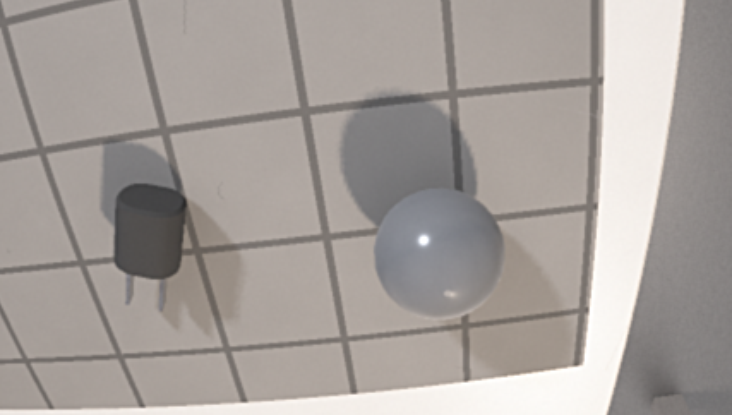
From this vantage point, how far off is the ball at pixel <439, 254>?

7.6 inches.

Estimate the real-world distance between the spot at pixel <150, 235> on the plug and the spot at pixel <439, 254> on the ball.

3.7 inches.

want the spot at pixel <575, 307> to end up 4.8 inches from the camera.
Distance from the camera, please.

10 inches.

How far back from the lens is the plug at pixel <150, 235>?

8.3 inches.

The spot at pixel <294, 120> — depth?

8.4 inches.

